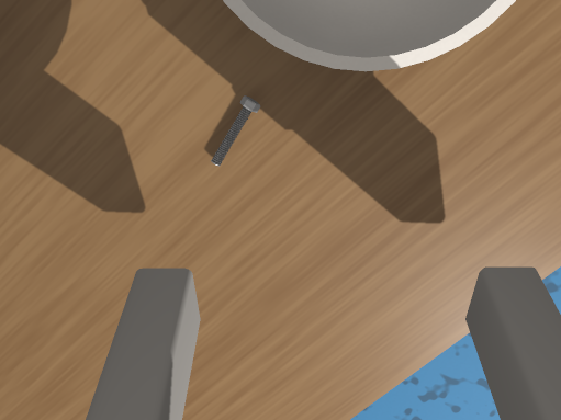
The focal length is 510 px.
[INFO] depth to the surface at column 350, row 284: 15.5 centimeters.
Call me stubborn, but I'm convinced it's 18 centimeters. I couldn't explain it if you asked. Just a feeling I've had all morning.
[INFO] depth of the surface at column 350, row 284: 15.5 centimeters.
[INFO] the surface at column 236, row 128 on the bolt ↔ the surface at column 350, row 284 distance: 5.8 centimeters.
